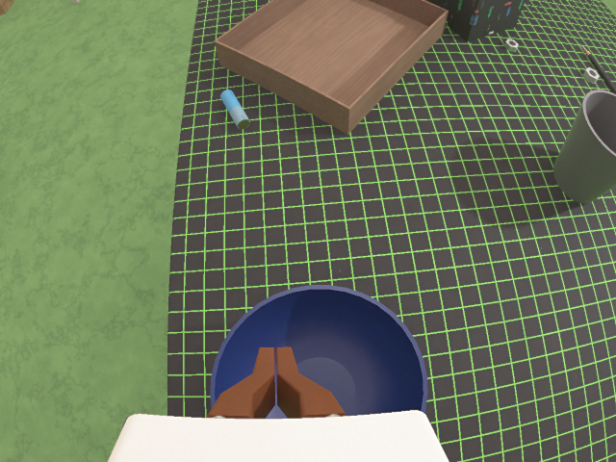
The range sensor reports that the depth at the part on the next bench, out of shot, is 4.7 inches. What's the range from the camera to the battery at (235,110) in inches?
15.7

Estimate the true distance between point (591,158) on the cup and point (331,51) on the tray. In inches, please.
12.1

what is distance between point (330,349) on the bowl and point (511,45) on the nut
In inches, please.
17.2

